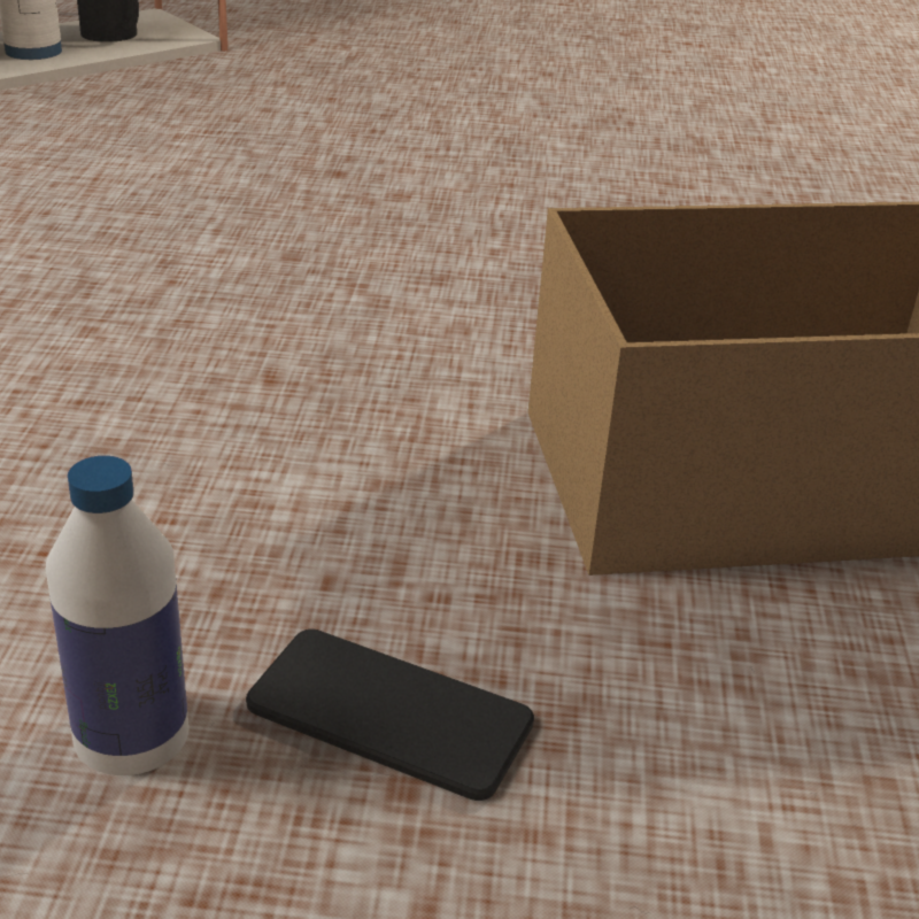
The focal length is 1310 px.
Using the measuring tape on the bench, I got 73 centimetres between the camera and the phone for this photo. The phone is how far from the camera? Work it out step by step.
Distance ≈ 73.0 cm (your figure)
No estimate is needed, so the answer is 73.0 cm.
